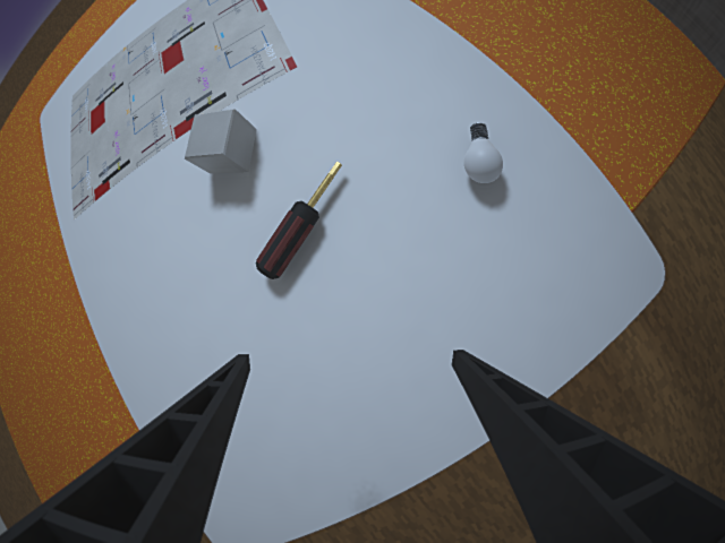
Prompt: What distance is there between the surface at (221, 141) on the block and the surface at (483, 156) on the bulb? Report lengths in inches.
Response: Roughly 6.9 inches

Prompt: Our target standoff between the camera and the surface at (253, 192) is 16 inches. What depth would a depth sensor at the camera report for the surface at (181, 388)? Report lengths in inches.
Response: Roughly 10.1 inches

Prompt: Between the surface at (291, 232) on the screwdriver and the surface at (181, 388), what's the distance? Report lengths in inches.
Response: Roughly 6.4 inches

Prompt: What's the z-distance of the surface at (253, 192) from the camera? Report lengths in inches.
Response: Roughly 10.3 inches

